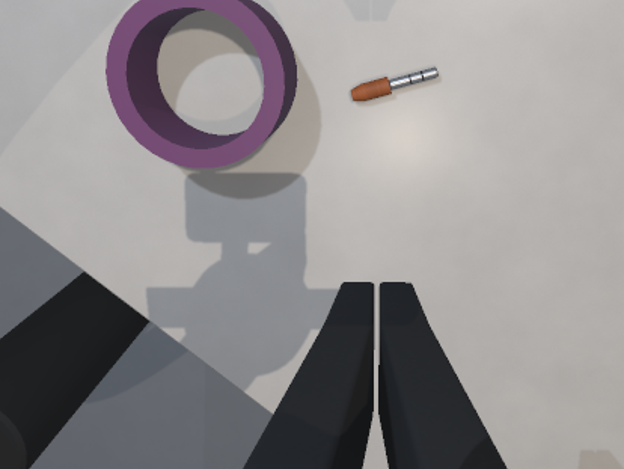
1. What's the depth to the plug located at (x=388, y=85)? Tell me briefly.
The plug located at (x=388, y=85) sits 37.8 cm from the camera.
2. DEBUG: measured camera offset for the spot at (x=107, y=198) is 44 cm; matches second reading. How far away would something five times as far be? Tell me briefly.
That comes to 220 cm.
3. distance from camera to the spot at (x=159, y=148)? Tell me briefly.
Measured from the camera, the spot at (x=159, y=148) is 37.3 cm away.
